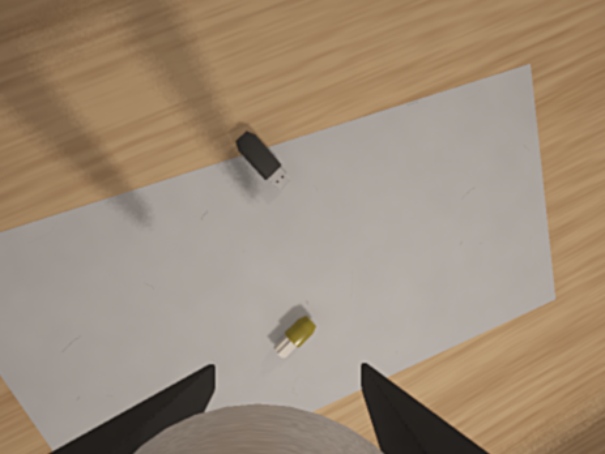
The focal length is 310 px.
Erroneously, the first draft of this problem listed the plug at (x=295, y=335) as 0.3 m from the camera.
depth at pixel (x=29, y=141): 0.206 m
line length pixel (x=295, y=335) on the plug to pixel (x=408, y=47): 0.243 m
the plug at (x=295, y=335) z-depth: 0.245 m
